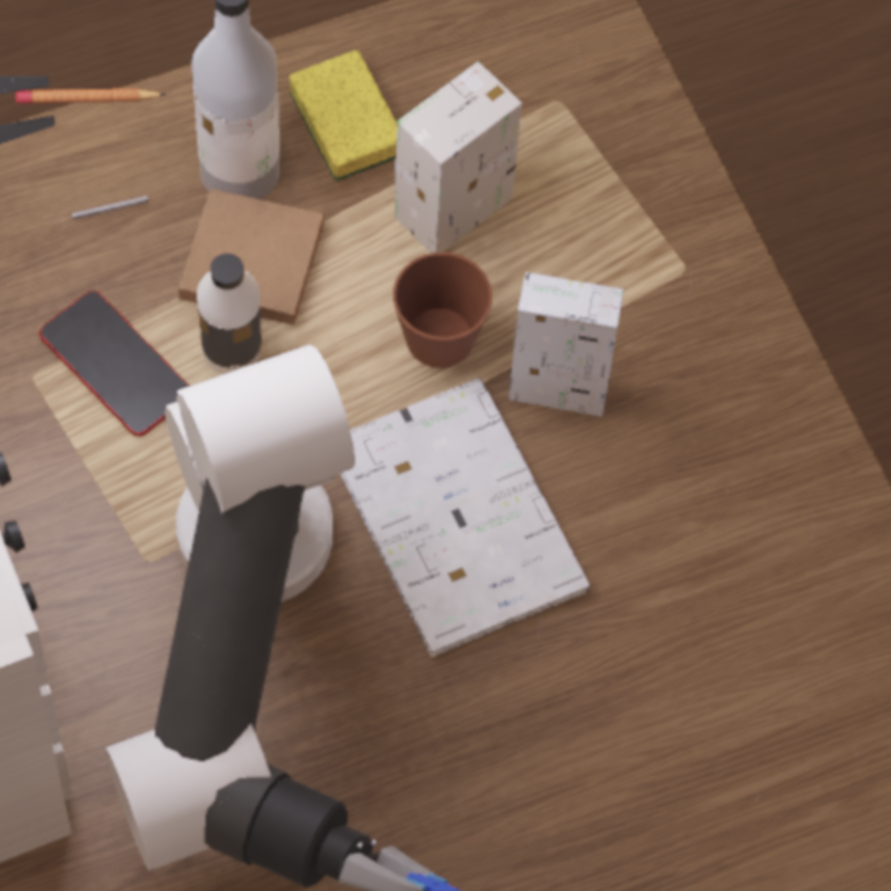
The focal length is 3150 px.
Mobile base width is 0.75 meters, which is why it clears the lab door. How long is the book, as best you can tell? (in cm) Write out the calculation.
Distance from the camera ≈ 279.3 cm
Endpoints: (405, 410), (510, 621)
Size in the image = √((510 - 405)² + (621 - 410)²) = 236 px
Real size = distance from the camera · size in the image / focal length = 279.3 · 236 / 3150 = 20.9 cm
